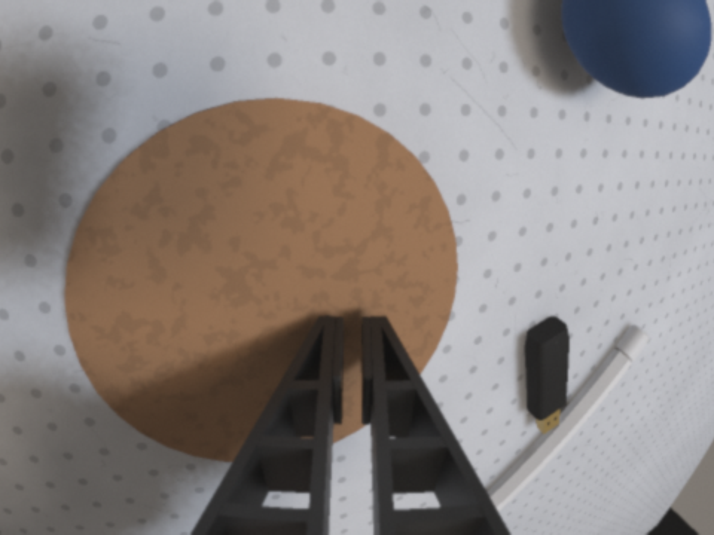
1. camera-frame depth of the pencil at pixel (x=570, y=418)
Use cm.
Maybe 16.2 cm.
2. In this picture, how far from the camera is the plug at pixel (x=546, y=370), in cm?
That's 13.4 cm.
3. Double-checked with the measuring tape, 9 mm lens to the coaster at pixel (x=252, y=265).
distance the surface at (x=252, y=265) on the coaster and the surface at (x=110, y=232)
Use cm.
Close to 3 cm.
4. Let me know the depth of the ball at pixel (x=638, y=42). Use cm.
About 7.2 cm.
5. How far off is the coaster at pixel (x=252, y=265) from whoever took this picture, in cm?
I think there's been a mix-up: it looks like 9 cm, not 9 mm.
